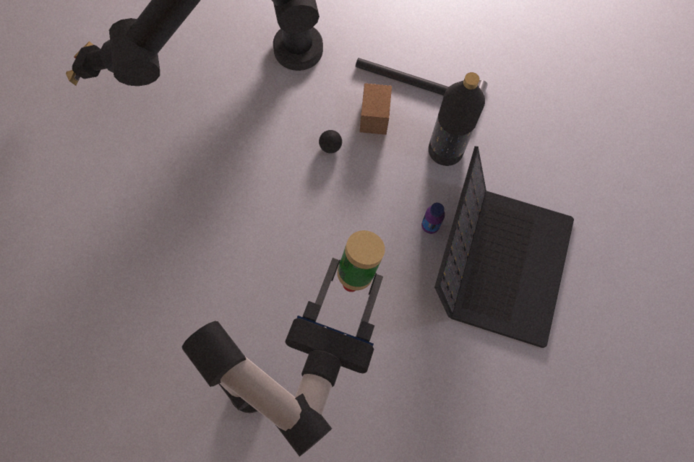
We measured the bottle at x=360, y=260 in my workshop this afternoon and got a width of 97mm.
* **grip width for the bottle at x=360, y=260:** 97mm
